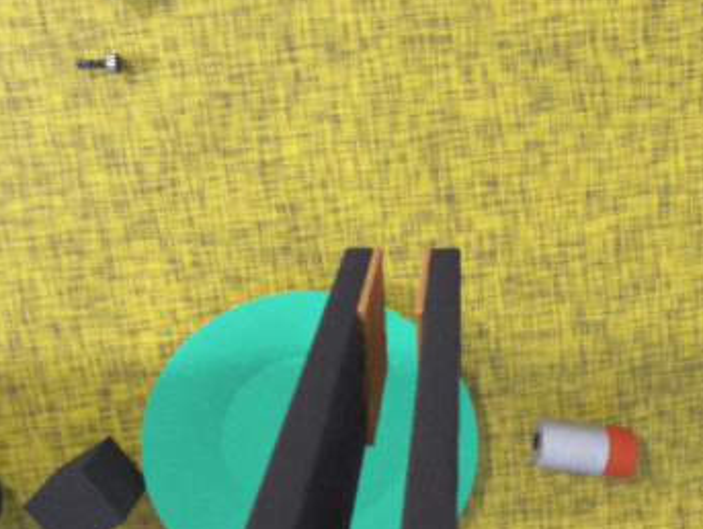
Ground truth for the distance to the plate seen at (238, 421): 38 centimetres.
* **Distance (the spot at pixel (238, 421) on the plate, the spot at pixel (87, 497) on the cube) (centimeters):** 7.5
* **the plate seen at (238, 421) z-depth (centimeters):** 38
